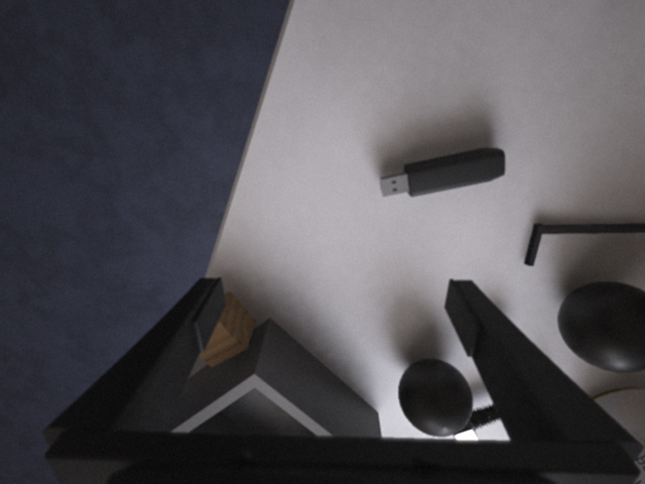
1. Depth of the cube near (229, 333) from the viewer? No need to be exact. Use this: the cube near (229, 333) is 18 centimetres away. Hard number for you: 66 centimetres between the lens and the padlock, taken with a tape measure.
18 centimetres
